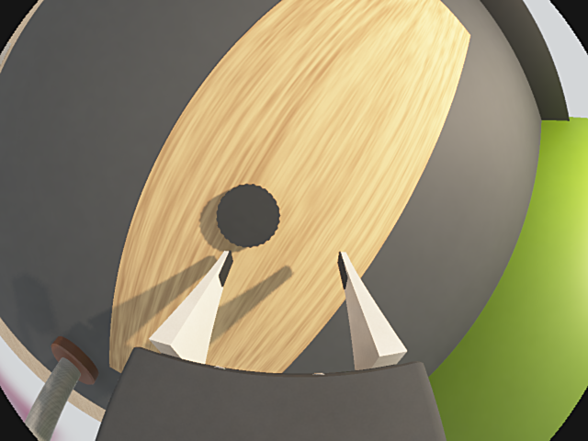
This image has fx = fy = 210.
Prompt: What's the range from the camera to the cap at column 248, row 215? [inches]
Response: 5.6

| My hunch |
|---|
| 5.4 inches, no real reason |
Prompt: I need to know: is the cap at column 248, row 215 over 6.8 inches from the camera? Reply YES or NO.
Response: NO.

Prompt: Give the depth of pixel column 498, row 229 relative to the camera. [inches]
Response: 9.5

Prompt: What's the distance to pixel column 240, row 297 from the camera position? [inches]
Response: 6.6

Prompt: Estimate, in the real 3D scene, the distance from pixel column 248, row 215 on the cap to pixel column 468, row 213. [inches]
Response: 10.6

